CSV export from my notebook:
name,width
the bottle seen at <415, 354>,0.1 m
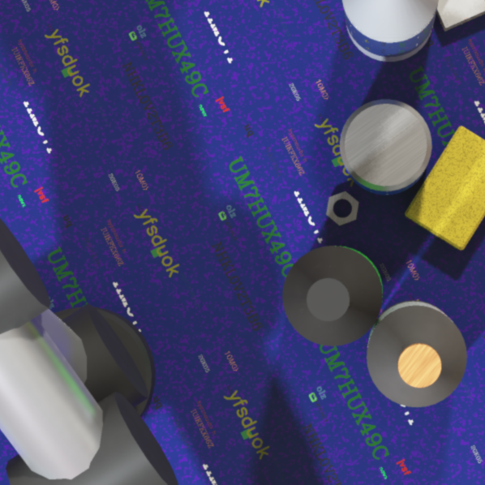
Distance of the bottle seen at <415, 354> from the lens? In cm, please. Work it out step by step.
Real size = 10.0 cm (given)
Opposite edges: (378, 318), (452, 392)
Size in pixels = sqrt((452 - 378)^2 + (392 - 318)^2) = 105 px
Focal length ≈ 1900 px
Depth = focal length * real size / size in pixels = 1900 * 10.0 / 105 = 181.0 cm
